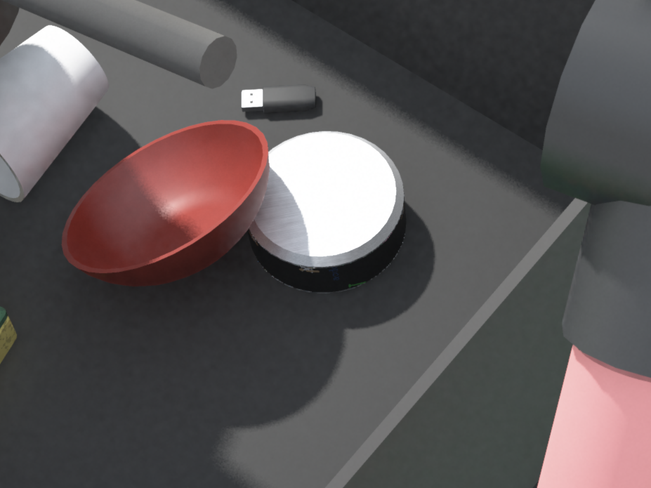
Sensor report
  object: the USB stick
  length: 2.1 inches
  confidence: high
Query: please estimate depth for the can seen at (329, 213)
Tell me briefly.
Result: The depth is 37.7 inches.
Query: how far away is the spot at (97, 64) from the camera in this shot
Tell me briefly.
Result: The camera is 39.5 inches from the spot at (97, 64).
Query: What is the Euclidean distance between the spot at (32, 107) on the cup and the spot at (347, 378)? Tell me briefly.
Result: ~8.7 inches
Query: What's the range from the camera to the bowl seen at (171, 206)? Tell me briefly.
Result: It's 39 inches away.
